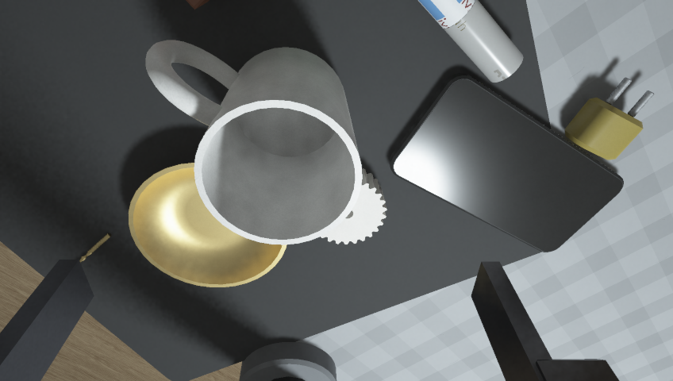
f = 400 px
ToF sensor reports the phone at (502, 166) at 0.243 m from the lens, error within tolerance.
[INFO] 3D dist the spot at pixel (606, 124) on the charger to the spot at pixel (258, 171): 0.188 m
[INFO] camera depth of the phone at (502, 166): 0.243 m
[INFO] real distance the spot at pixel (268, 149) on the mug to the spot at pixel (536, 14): 0.158 m
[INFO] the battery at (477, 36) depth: 0.191 m
